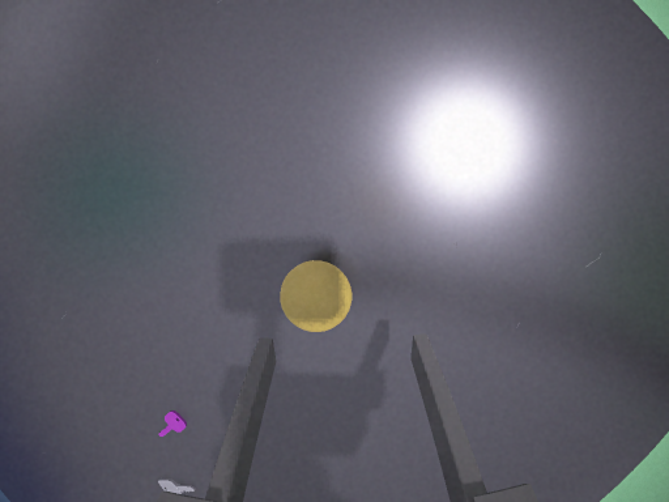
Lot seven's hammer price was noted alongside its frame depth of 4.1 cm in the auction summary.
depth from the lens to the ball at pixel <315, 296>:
17 cm.
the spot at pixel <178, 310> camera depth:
22 cm.
